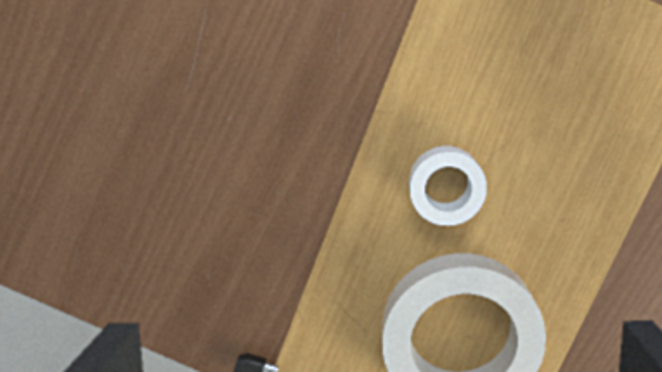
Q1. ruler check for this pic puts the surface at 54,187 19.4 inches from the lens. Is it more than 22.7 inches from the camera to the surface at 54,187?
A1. no

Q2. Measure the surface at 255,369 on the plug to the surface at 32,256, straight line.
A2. 8 inches

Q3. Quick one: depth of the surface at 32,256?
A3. 20.1 inches.

